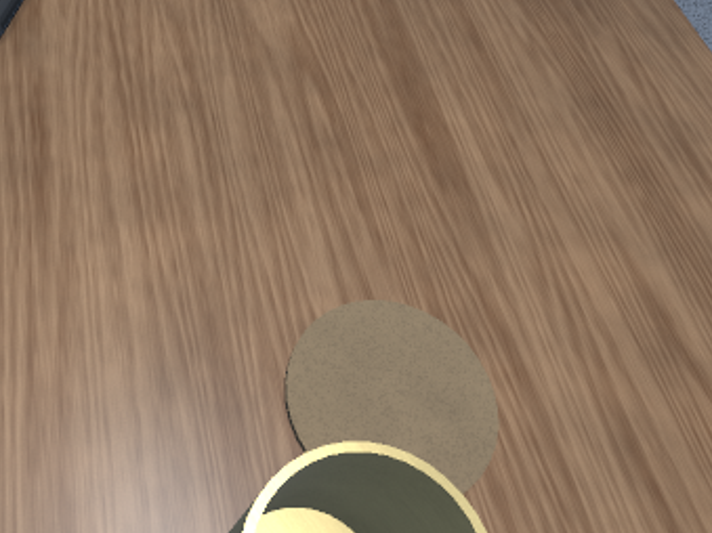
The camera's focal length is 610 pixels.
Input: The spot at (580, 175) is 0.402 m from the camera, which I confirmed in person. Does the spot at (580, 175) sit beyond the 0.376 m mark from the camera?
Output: yes
